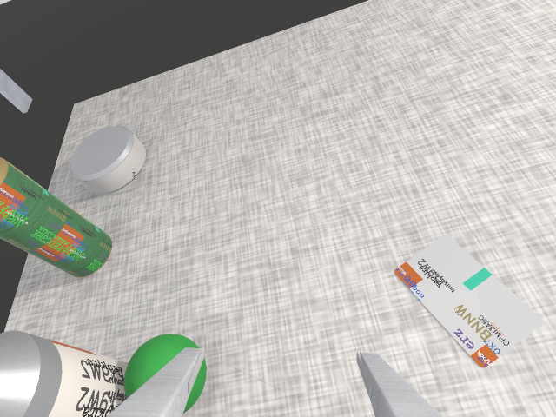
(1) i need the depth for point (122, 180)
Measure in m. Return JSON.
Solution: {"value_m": 0.41}
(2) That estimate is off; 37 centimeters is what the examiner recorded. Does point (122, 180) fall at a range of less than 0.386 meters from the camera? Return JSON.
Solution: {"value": true}
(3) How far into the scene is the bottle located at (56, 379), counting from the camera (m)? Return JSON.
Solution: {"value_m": 0.18}
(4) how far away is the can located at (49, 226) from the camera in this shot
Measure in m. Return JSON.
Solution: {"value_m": 0.271}
